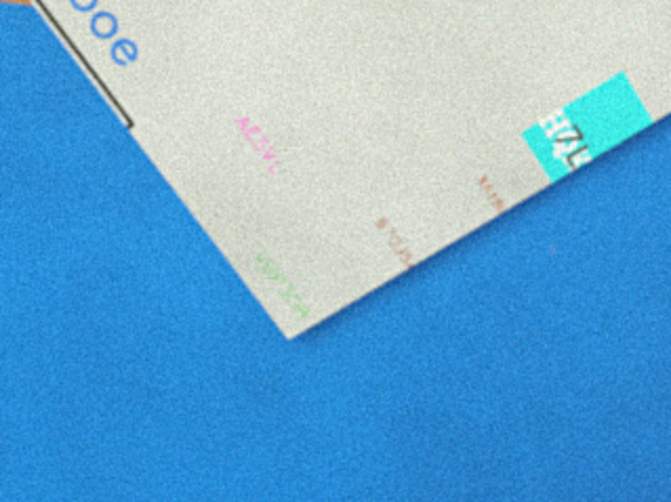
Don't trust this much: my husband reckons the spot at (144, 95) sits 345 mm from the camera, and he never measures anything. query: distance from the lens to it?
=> Along the camera's viewing axis, the spot at (144, 95) is 394 mm out.
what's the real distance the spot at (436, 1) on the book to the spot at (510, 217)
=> As the crow flies, the spot at (436, 1) on the book to the spot at (510, 217) is 82 mm.
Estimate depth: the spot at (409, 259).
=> The depth at the spot at (409, 259) is 398 mm.
